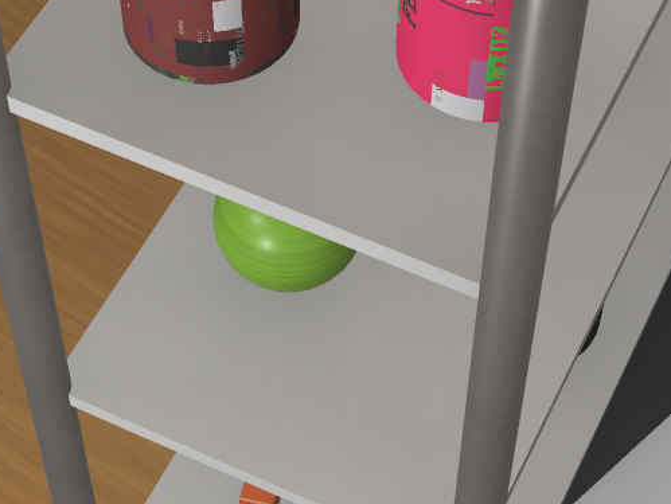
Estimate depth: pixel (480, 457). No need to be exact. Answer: 29in
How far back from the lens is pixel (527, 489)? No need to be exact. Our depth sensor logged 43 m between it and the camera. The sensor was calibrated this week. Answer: That 43 m doesn't fit this picture. I'd estimate 43in.
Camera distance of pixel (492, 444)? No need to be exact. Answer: 28in
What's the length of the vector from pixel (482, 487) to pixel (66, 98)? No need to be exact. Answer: 8in
